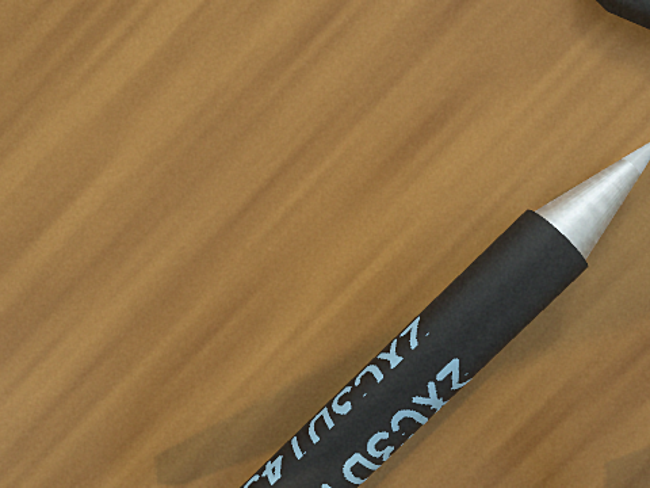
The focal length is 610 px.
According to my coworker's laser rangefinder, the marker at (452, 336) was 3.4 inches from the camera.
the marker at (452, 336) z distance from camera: 3.4 inches.
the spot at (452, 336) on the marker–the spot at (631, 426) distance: 1.5 inches.
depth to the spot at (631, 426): 3.8 inches.
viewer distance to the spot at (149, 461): 4.1 inches.
